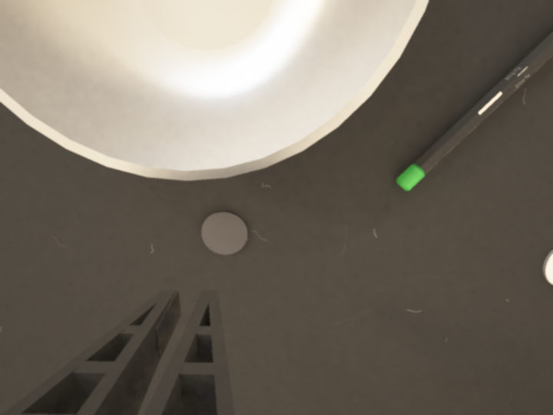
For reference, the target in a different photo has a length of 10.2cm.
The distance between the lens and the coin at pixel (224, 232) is 15cm.
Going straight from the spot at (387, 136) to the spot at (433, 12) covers 4.9cm.
